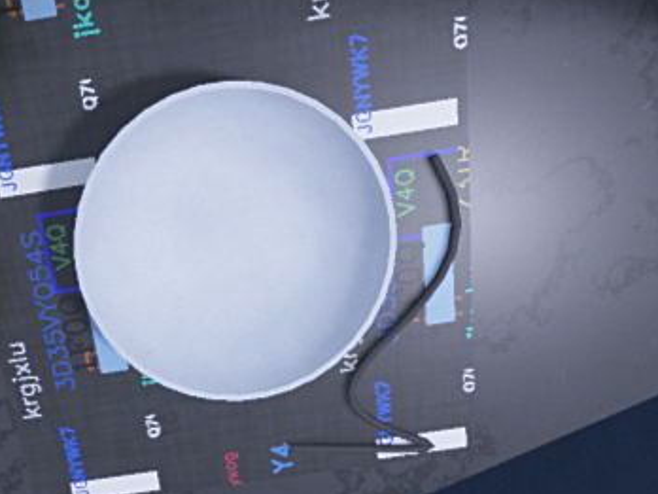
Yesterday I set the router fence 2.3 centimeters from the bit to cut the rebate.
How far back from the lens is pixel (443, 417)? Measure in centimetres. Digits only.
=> 41.5
